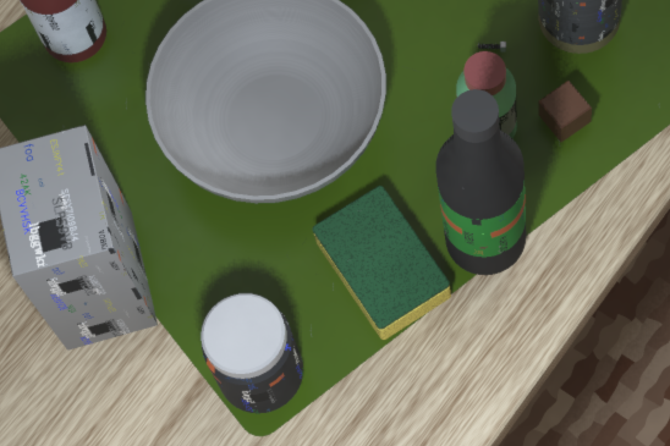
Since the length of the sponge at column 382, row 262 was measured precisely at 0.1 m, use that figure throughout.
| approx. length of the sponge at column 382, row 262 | 0.1 m |
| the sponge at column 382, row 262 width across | 0.06 m |
